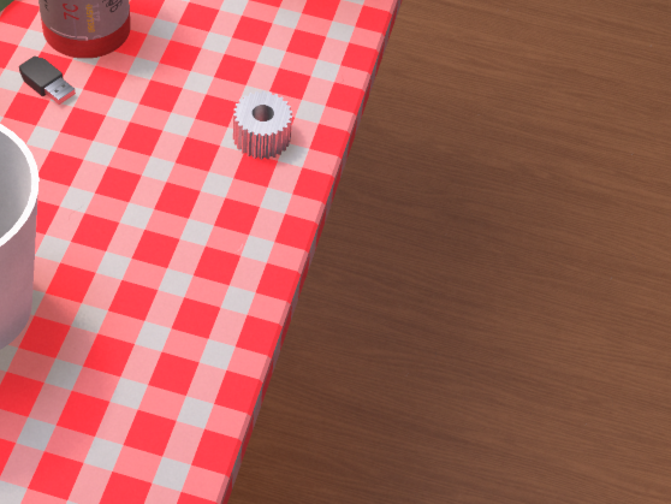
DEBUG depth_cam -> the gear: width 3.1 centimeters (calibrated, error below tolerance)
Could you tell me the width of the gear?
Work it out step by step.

Real size = 3.1 cm, as given
So the width is 3.1 cm.
